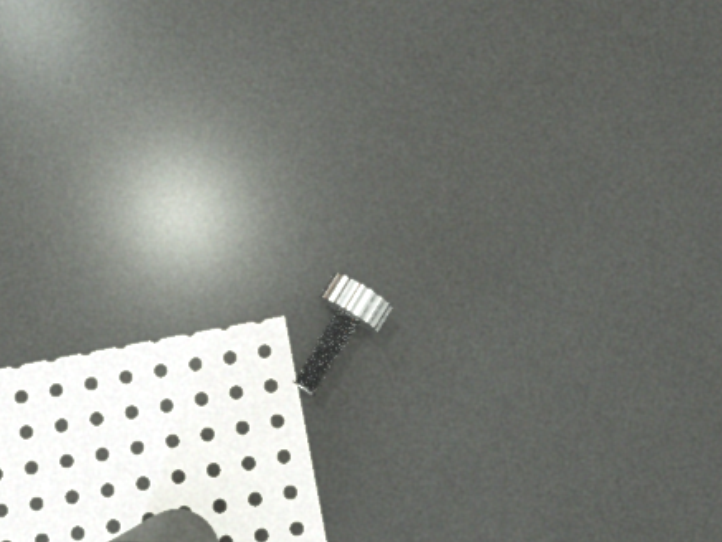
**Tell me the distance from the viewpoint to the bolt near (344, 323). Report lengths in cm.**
35

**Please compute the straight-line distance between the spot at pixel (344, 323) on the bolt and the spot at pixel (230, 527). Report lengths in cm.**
13.4

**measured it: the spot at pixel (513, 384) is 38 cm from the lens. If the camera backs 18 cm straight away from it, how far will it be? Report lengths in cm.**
56

